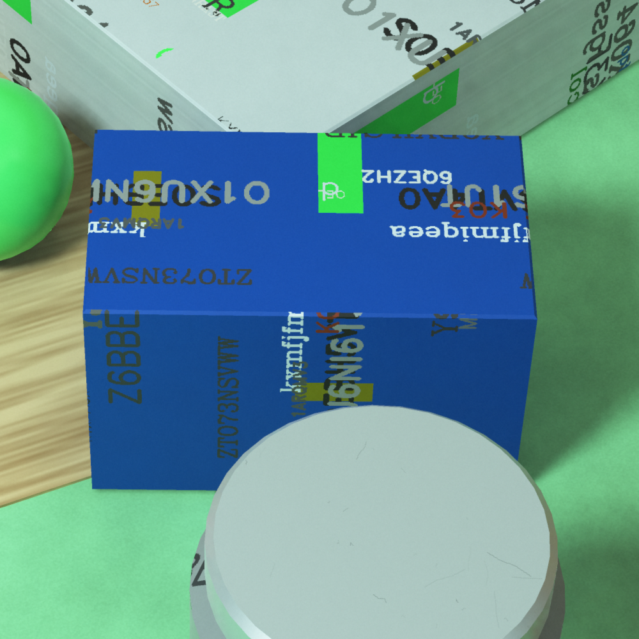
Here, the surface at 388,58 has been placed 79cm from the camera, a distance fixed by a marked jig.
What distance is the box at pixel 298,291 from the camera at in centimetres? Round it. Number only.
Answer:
70
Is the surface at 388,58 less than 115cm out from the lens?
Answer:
Yes
